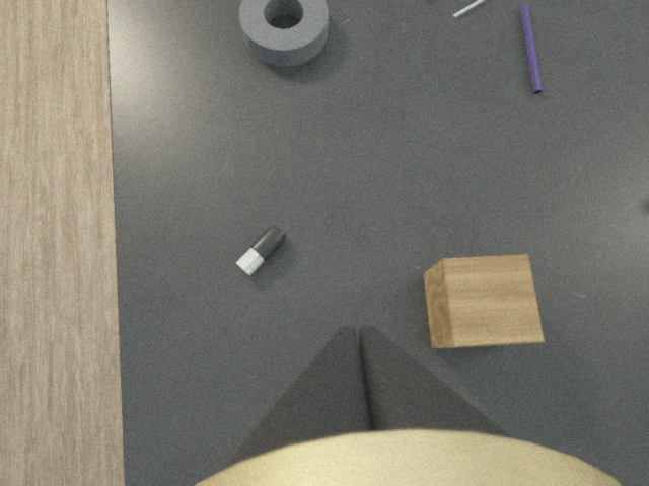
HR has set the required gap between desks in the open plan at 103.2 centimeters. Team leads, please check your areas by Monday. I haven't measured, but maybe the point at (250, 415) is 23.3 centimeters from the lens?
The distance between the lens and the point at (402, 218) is 30.6 centimeters.
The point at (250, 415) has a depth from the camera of 27.1 centimeters.
